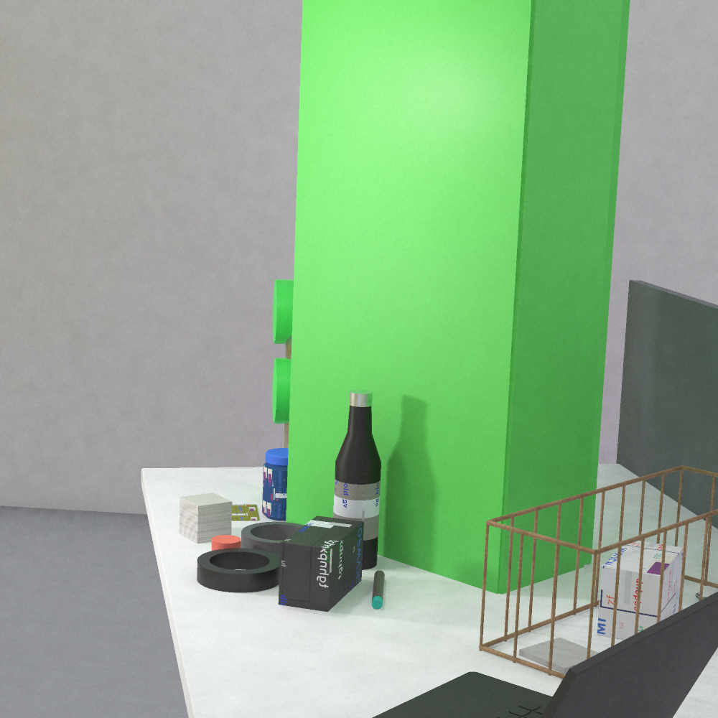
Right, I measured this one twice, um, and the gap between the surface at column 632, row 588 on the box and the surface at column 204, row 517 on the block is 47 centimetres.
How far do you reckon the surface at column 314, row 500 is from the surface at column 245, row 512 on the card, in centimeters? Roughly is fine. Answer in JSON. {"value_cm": 11}
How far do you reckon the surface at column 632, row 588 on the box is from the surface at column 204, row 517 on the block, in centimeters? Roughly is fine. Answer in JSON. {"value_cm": 47}
